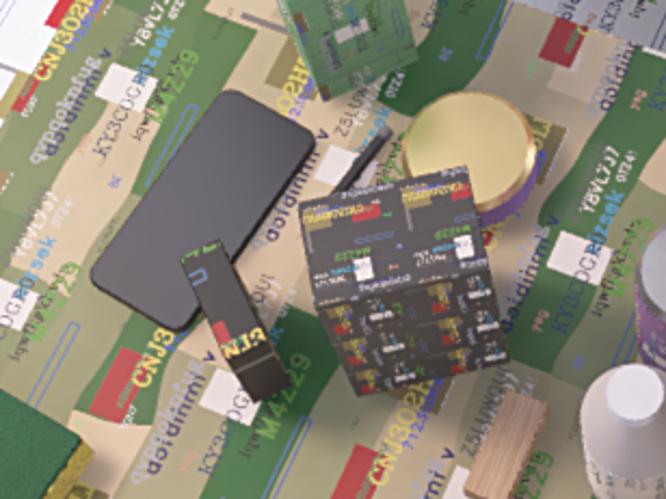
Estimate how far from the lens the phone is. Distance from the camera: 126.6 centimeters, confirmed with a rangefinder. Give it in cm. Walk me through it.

Depth: about 126.6 cm (as stated)
There's nothing to calculate: the depth is 126.6 cm.
